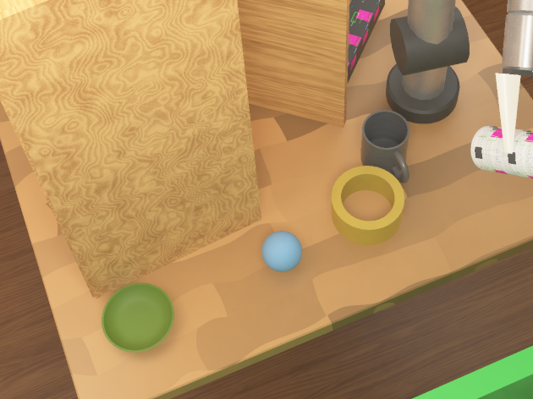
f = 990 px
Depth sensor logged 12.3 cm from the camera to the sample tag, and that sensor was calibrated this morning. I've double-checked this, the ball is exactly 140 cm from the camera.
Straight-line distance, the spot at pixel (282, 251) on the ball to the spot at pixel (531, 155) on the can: 42.3 cm.
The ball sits 140 cm from the camera.
